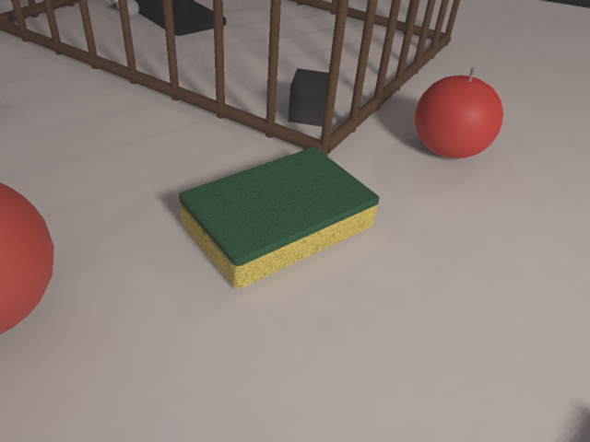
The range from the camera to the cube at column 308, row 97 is 412 millimeters.
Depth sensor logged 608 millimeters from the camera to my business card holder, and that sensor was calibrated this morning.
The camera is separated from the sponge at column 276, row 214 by 298 millimeters.
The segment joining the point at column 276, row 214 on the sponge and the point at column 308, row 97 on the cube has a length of 152 millimeters.
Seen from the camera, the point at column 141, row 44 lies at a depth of 530 millimeters.
